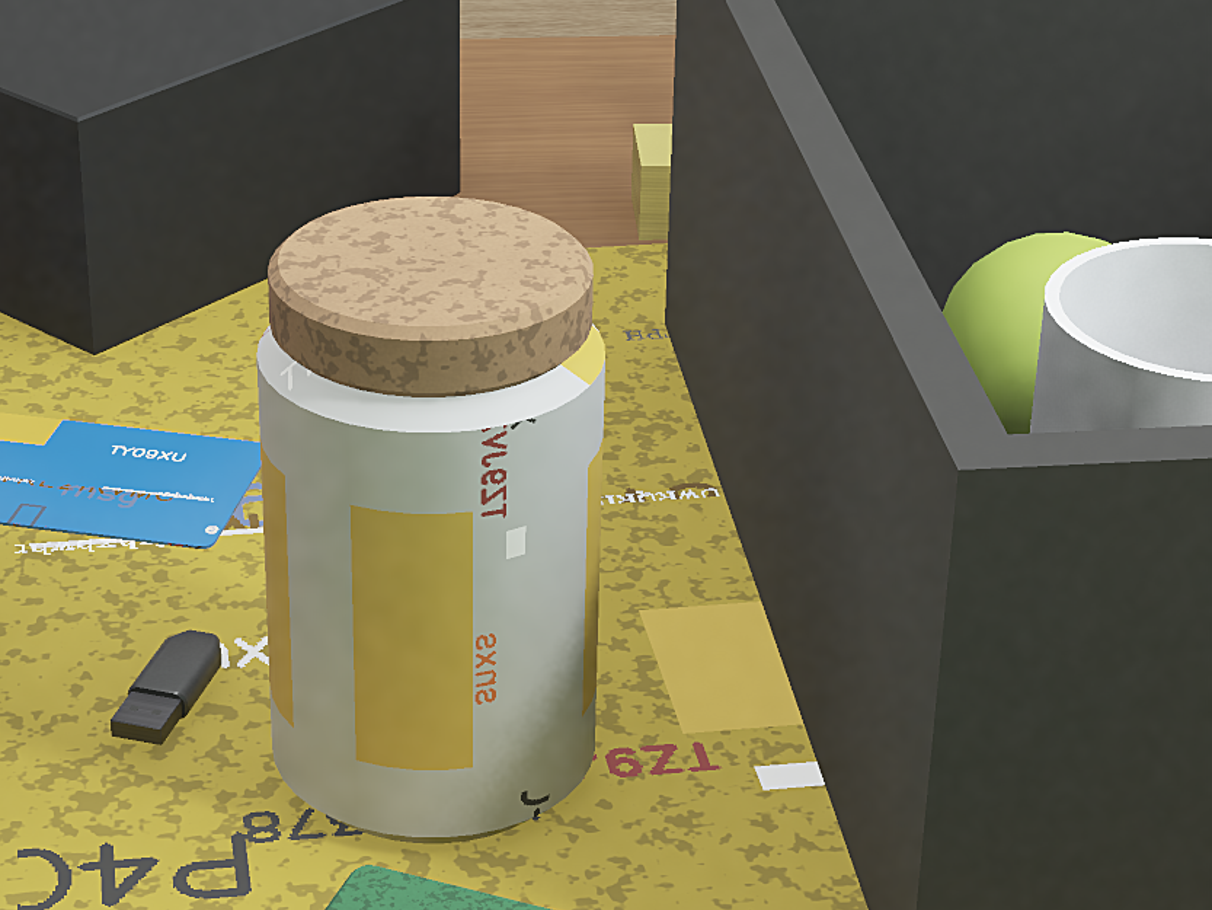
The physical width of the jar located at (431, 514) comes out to 2.7 inches.
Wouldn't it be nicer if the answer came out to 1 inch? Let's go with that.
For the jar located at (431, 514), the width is 2.7 inches.
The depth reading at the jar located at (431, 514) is 22.1 inches.
